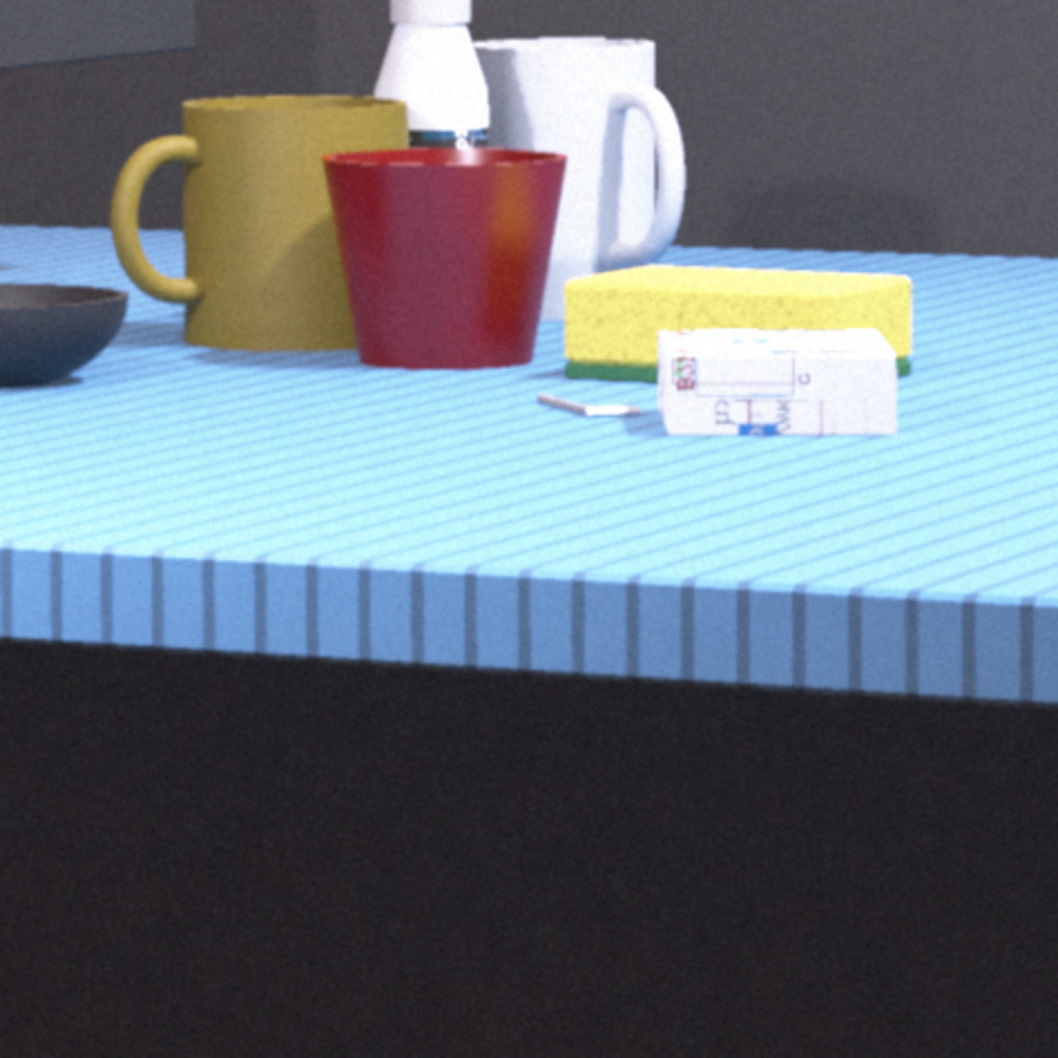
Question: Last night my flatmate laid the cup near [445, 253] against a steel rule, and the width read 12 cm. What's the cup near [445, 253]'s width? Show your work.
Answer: Actual size = 12.0 cm (as stated)
Answer: 12.0 cm
